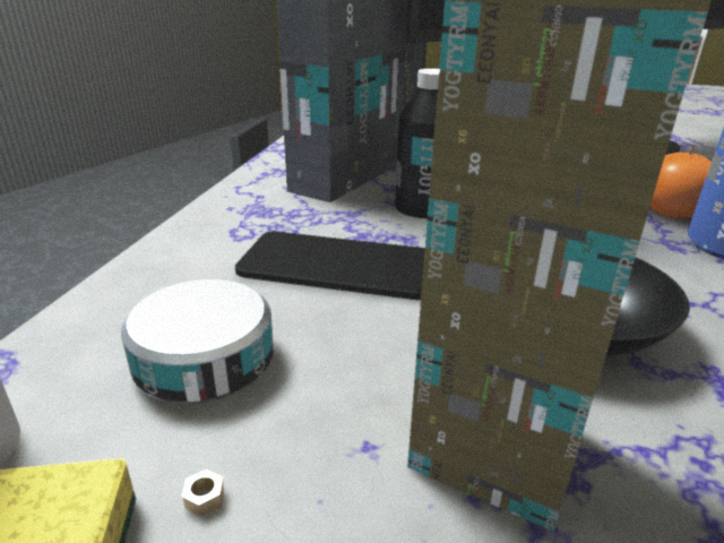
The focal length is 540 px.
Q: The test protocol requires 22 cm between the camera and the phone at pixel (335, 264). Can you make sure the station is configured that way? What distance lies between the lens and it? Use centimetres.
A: 42.7
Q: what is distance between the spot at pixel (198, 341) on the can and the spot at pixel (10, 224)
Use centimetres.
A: 244.8
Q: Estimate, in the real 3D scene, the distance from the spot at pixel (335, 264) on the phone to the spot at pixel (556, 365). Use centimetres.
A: 25
